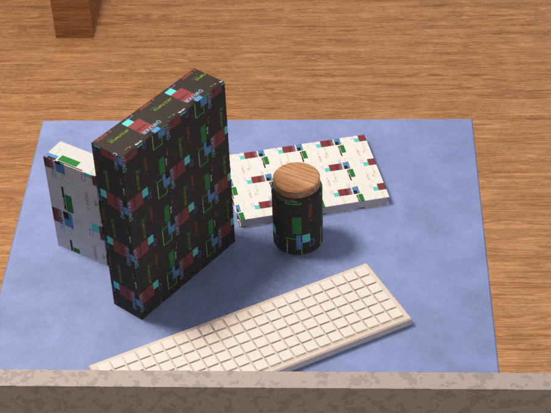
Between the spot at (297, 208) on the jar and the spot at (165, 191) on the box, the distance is 0.21 m.
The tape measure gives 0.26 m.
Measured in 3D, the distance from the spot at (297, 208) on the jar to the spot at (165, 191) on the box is 0.26 m.
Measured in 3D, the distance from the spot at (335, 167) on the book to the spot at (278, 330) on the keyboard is 0.45 m.
